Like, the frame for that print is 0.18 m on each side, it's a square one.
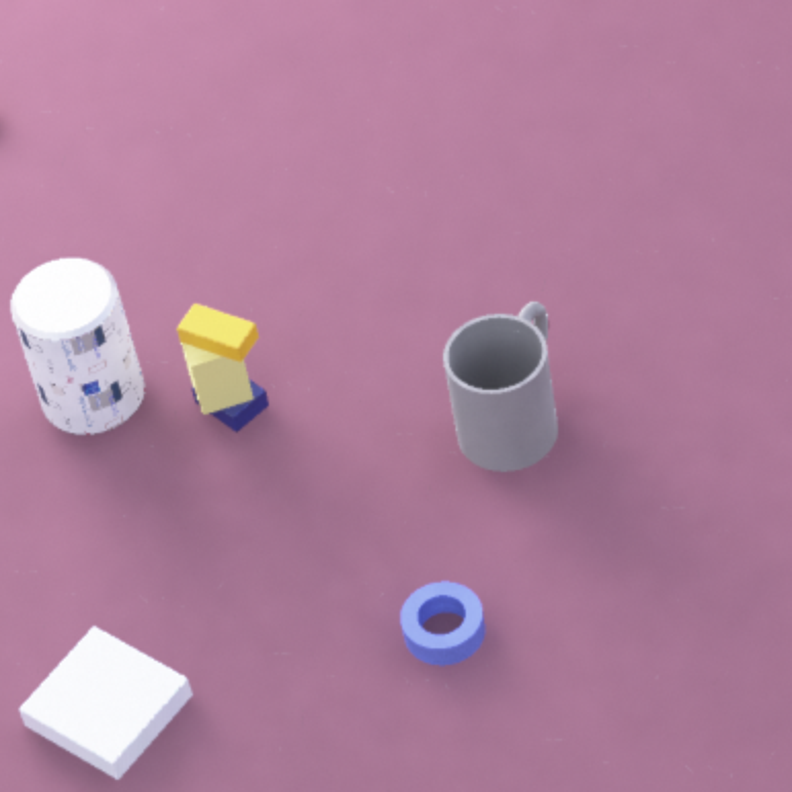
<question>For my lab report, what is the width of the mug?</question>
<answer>Roughly 0.07 m</answer>
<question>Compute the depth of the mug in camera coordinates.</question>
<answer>Roughly 2.23 m</answer>
